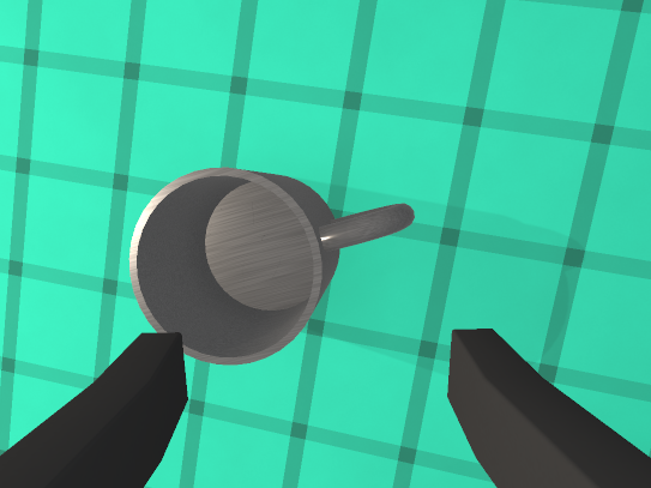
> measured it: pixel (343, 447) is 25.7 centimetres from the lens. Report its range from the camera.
The depth is 25.7 centimetres.
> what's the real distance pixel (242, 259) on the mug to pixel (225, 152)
It comes to 5.6 centimetres.
